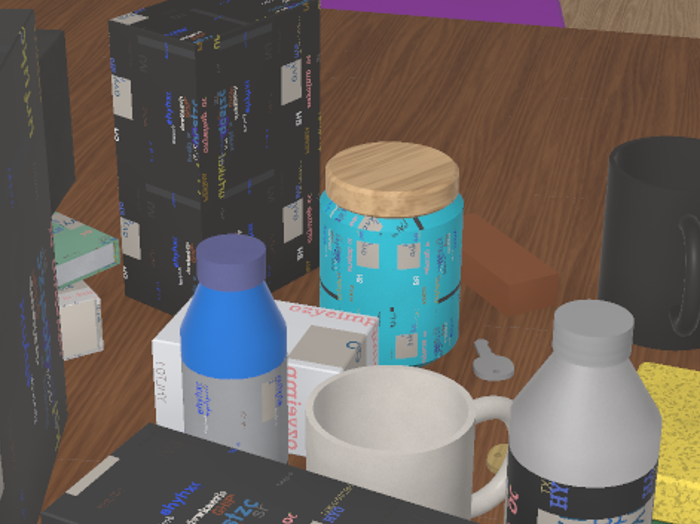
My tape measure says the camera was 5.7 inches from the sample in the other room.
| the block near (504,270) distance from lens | 36.2 inches |
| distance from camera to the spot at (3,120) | 25.9 inches |
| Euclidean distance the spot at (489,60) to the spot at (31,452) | 26.5 inches |
